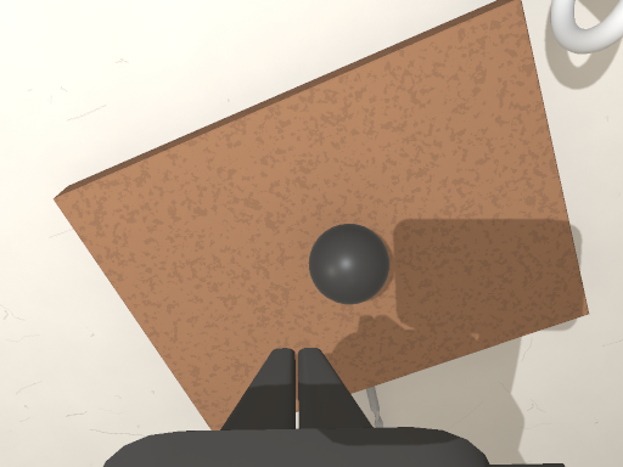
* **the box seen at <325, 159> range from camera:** 10.7 inches
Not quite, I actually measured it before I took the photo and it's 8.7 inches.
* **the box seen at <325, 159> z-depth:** 8.7 inches
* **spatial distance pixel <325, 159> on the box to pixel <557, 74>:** 4.3 inches
